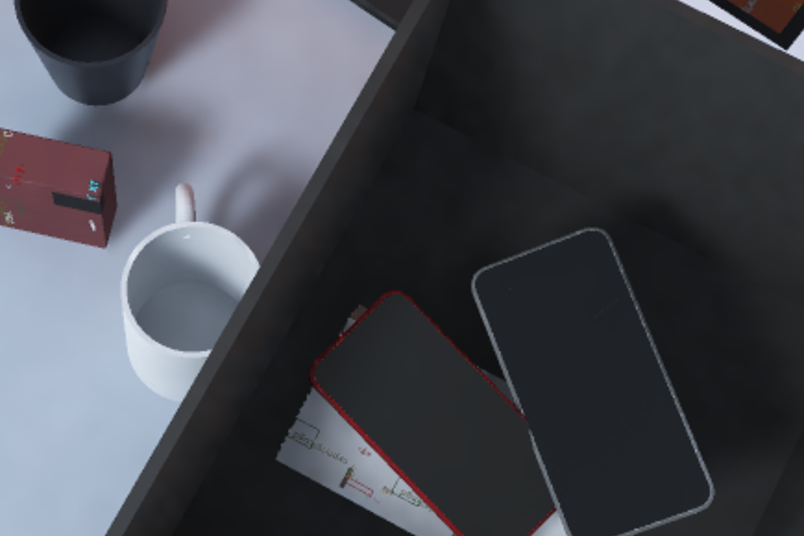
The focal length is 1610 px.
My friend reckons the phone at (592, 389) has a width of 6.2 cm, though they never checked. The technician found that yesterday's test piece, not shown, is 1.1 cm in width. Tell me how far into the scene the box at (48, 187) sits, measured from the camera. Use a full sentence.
The depth of the box at (48, 187) is 87.5 cm.

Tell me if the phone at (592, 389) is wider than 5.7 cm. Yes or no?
yes

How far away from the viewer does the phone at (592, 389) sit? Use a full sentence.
Along the camera's viewing axis, the phone at (592, 389) is 83.4 cm out.

